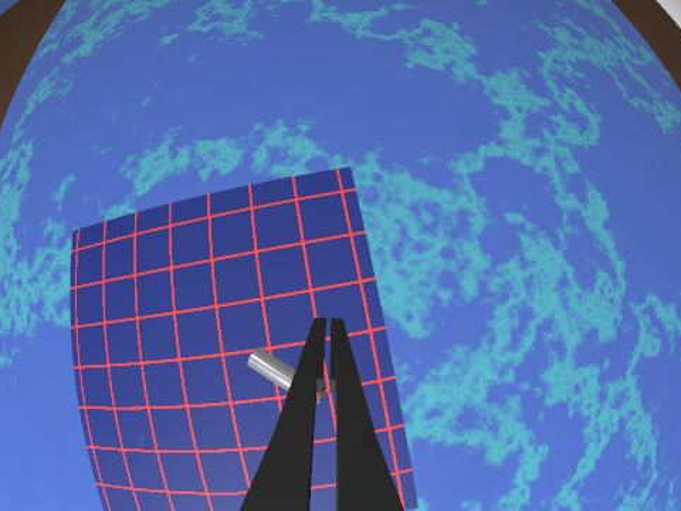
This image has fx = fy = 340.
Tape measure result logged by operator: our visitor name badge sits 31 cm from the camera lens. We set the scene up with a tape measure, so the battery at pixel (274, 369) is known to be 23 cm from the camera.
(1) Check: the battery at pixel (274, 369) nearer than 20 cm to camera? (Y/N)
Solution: N
